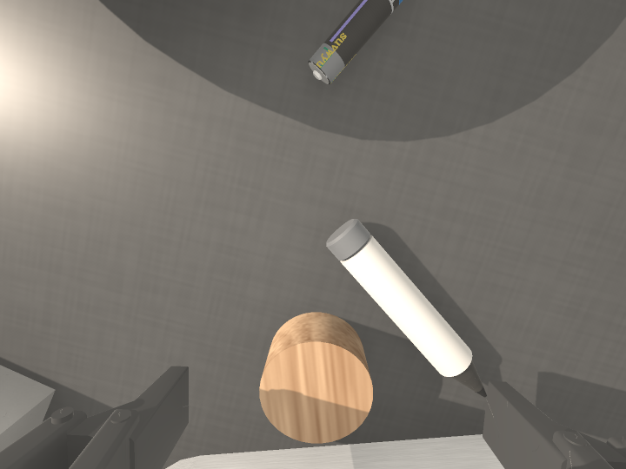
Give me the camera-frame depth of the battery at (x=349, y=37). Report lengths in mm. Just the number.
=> 103
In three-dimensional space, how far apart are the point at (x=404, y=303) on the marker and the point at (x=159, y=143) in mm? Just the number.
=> 109
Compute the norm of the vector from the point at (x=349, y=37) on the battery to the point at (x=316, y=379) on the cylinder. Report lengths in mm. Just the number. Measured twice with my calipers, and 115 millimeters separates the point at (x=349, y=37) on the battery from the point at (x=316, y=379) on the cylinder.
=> 115
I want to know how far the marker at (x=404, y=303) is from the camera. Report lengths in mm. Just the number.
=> 114
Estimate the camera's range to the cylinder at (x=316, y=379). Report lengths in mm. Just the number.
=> 110
